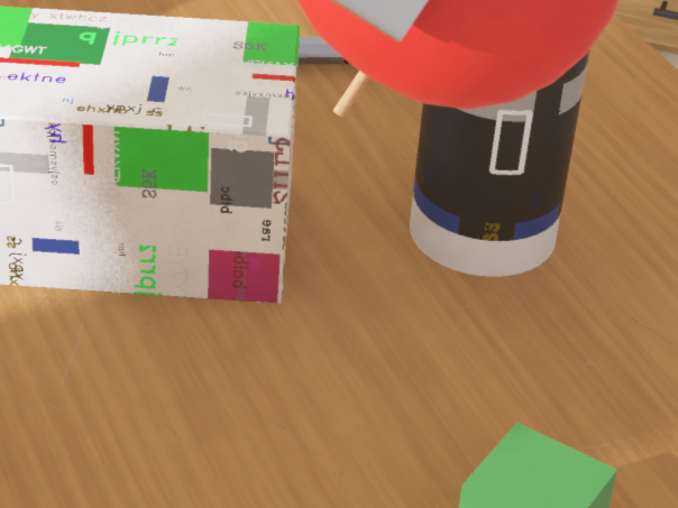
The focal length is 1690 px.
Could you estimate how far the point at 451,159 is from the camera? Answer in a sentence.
I'd say 55.6 cm.

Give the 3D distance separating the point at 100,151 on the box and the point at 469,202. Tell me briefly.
Roughly 12.4 cm.

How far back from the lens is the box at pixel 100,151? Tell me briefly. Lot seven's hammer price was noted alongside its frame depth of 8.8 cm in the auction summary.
About 52.3 cm.

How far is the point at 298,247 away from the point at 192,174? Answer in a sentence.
They're about 6.9 cm apart.

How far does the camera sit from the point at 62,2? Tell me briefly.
71 cm from the camera.

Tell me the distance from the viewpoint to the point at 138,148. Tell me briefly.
Estimated at 52.2 cm.

